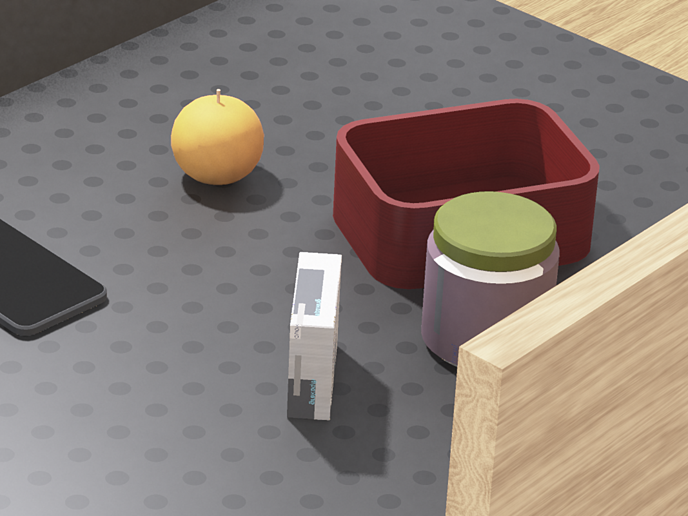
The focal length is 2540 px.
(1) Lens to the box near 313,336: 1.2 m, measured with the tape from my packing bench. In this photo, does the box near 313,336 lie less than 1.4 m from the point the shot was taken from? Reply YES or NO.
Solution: YES.
